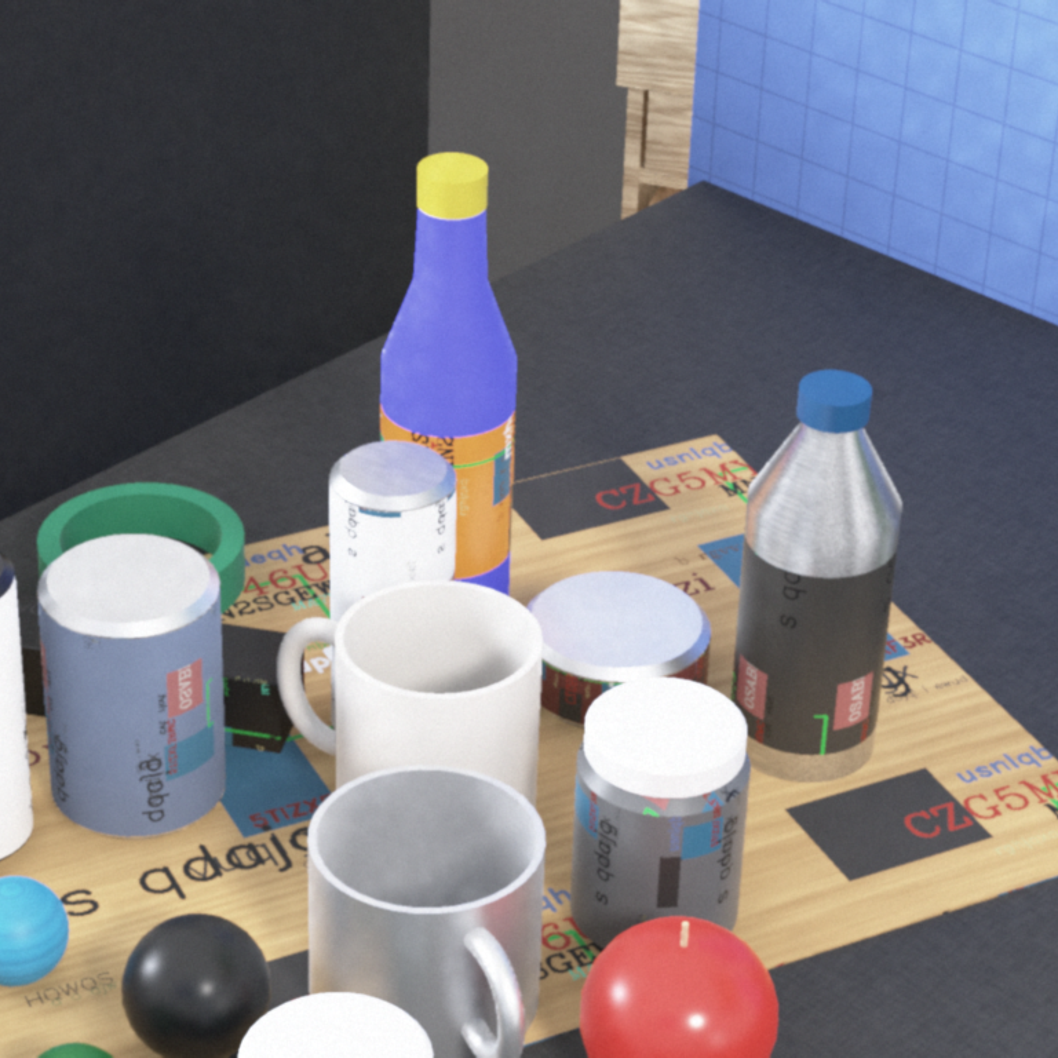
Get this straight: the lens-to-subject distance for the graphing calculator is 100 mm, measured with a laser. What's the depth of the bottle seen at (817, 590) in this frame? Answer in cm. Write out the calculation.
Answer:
True size ≈ 6.3 cm
Edge pixels: (742, 568), (891, 584)
Apparent size = √((891 - 742)² + (584 - 568)²) = 150 px
Focal length ≈ 3010 px
Depth = focal length · true size / apparent size = 3010 · 6.3 / 150 = 126.4 cm
